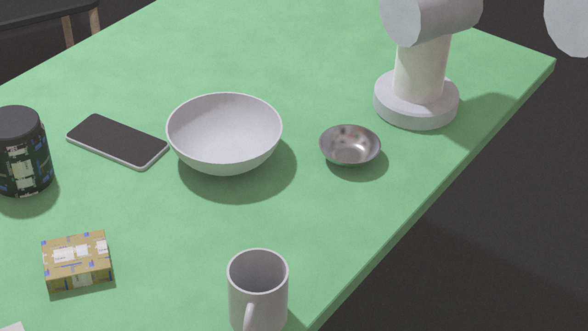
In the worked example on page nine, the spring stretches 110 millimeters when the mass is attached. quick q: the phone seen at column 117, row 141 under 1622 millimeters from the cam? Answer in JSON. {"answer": true}
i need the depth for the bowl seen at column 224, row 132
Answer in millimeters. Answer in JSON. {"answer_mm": 1282}
